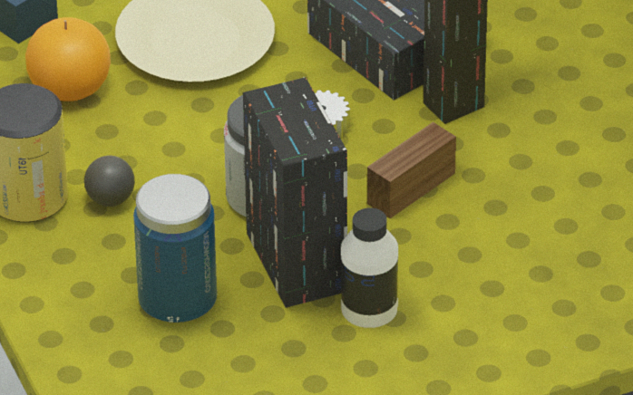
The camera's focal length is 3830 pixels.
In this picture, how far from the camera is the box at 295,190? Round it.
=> 11 ft
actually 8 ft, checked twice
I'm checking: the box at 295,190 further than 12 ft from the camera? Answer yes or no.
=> No
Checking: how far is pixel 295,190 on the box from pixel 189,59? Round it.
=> 1 ft
